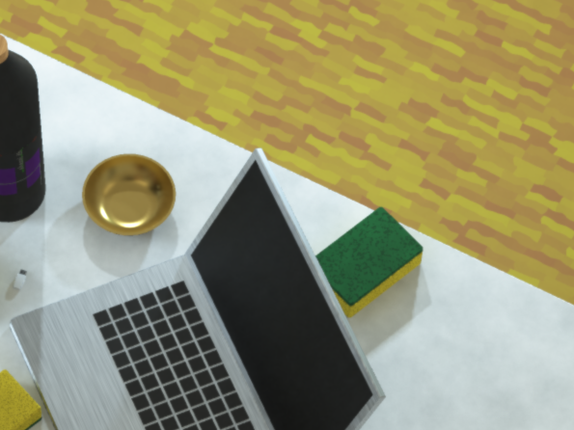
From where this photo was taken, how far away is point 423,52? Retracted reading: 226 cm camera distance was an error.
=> 449 cm
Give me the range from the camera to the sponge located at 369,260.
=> 343 cm
